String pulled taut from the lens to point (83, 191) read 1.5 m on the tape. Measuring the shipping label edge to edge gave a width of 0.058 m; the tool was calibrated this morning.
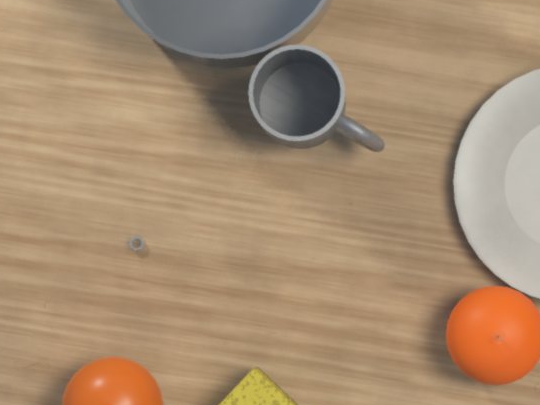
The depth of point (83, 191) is 1.5 m.
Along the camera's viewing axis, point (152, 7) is 1.5 m out.
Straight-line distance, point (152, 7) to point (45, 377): 0.3 m.
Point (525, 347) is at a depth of 1.4 m.
